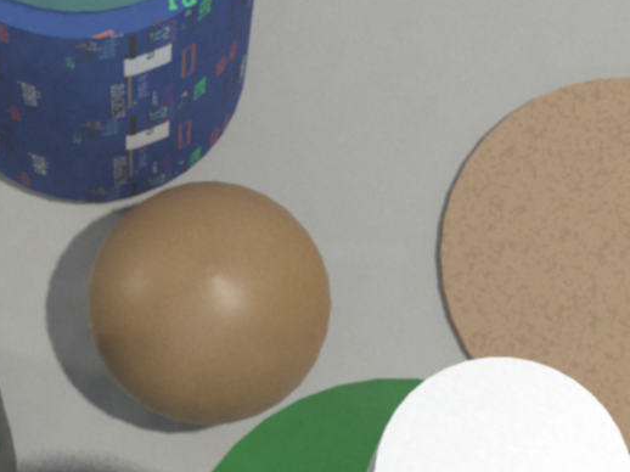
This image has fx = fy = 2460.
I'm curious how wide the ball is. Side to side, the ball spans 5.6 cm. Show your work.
Real size = 5.6 cm (your figure)
Answer: 5.6 cm
